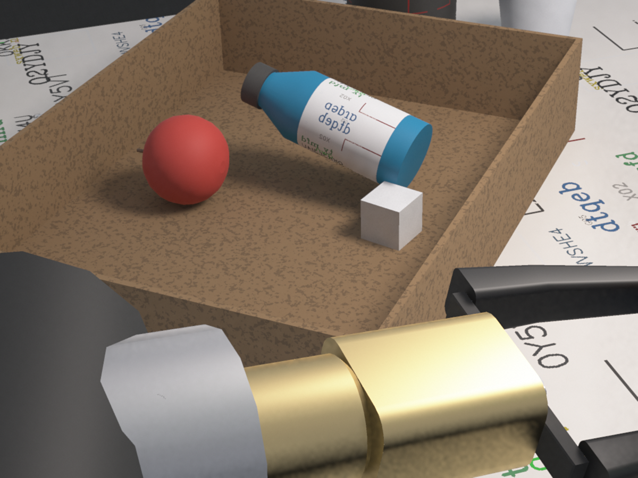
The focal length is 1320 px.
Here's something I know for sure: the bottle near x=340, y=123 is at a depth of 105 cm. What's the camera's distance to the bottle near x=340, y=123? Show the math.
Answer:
Depth ≈ 105.0 cm (given)
There's nothing to calculate: the depth is 105.0 cm.
